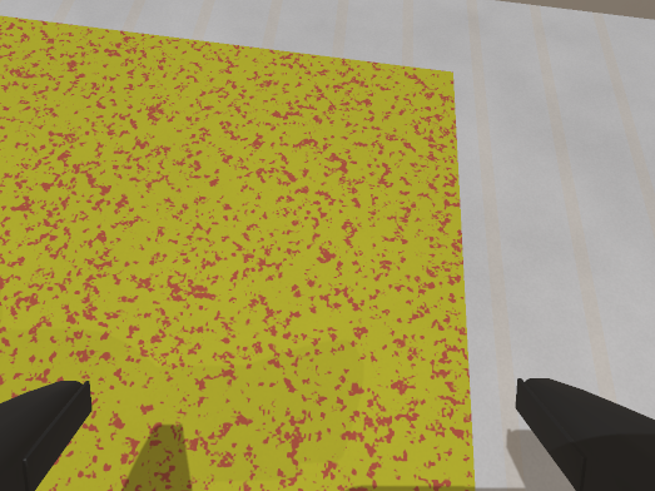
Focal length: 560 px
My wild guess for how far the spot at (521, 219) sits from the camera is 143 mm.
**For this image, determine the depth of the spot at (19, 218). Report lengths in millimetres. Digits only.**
160

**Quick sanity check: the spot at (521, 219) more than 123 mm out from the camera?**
Yes.

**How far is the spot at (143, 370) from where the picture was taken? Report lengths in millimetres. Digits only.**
141

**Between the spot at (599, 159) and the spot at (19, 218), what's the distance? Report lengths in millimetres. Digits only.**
191

